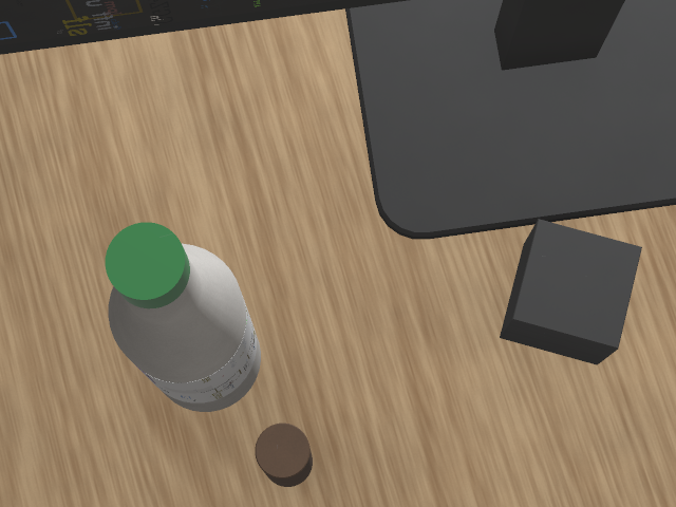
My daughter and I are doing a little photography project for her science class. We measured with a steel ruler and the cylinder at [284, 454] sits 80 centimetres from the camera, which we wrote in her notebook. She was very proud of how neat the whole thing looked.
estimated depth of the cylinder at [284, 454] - 80 centimetres
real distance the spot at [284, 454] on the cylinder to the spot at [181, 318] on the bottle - 16.5 centimetres
